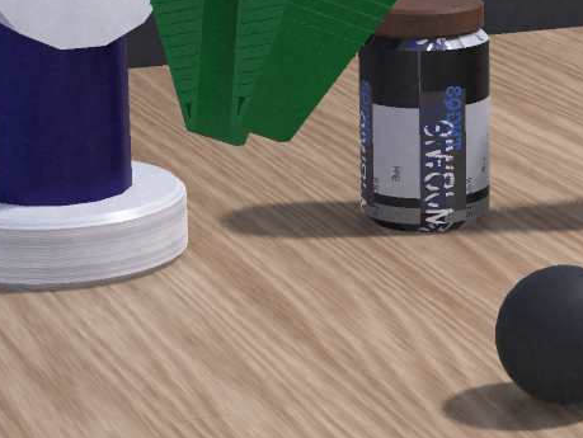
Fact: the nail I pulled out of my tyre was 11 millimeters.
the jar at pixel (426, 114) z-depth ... 1191 millimeters.
